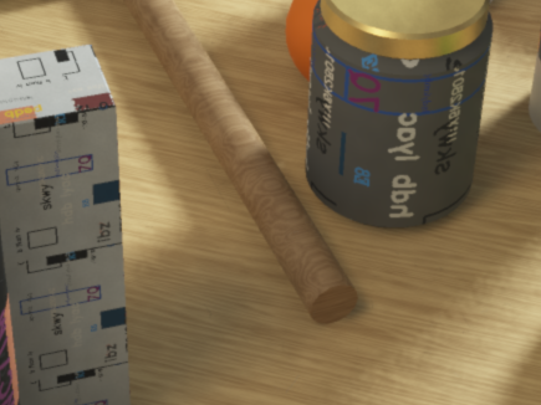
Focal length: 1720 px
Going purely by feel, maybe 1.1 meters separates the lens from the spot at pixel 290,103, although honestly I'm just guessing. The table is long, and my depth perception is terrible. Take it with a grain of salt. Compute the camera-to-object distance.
About 0.953 meters
